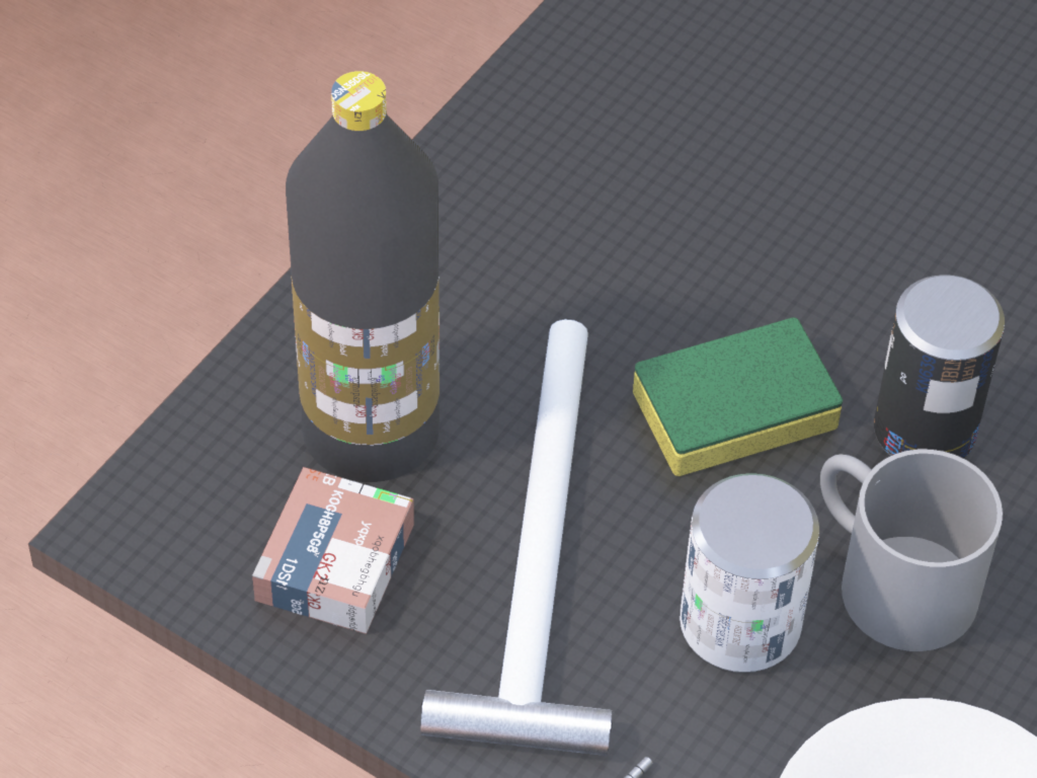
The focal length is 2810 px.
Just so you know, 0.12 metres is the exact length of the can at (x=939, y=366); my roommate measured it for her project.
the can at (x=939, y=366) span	0.12 metres
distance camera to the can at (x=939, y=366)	1.79 metres
